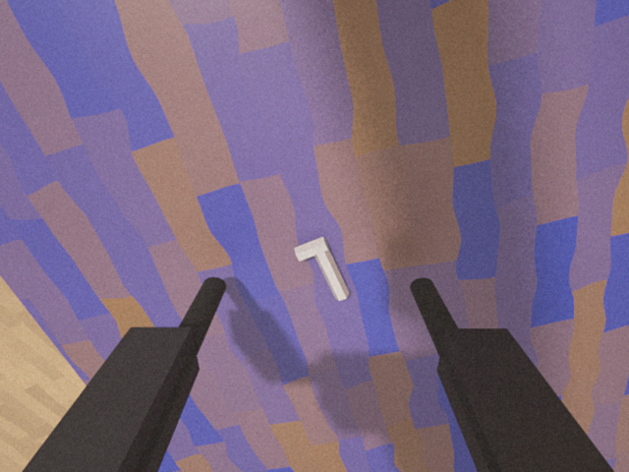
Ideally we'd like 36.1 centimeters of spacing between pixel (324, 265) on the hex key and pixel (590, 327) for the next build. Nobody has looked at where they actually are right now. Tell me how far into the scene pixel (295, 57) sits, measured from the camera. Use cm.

12.6

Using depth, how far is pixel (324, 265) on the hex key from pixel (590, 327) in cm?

15.1

